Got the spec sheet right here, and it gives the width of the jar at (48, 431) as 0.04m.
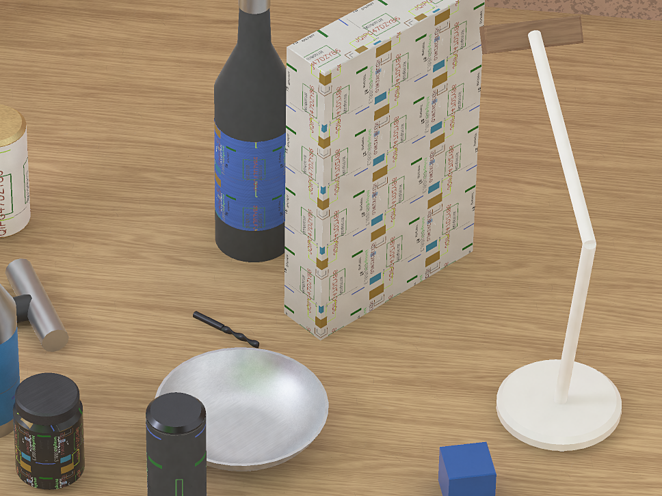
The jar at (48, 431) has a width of 0.04m.
